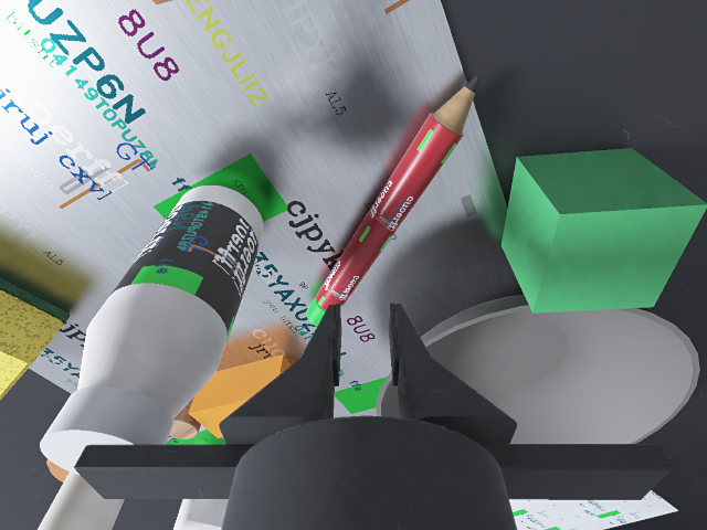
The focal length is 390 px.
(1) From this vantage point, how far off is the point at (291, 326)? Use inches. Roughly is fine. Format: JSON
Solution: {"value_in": 10}
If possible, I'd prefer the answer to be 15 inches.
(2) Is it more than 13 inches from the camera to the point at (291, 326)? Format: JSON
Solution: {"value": false}
